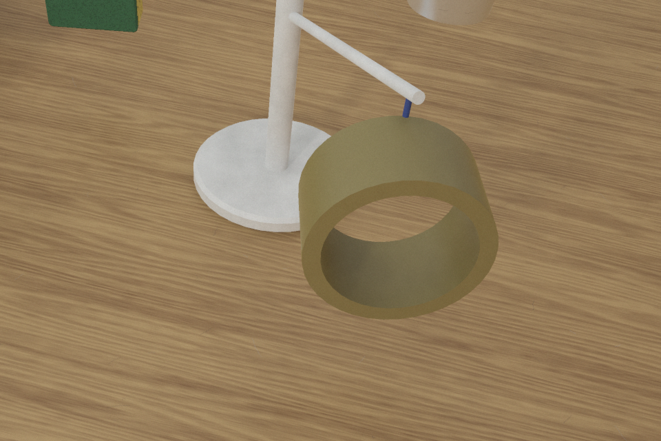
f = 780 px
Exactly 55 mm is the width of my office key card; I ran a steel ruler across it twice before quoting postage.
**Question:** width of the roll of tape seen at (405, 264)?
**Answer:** ~88 mm.

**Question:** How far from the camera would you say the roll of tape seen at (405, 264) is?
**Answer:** ~419 mm.

